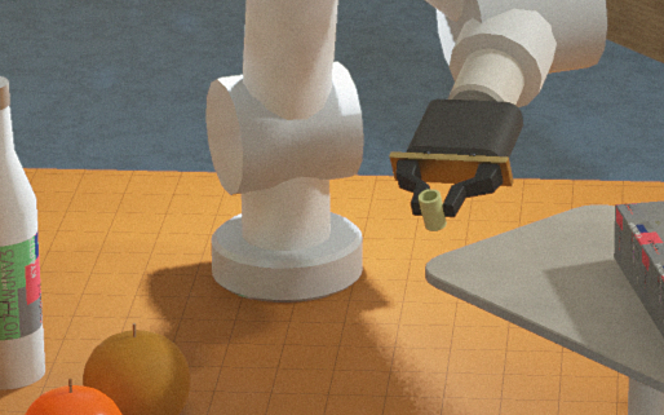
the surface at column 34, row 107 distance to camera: 5.38 meters.
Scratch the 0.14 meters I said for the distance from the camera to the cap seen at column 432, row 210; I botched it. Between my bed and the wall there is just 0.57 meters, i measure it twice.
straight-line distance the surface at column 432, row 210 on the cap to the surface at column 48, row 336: 0.39 meters.
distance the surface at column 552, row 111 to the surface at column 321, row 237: 2.86 meters.
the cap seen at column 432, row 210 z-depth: 2.19 meters.
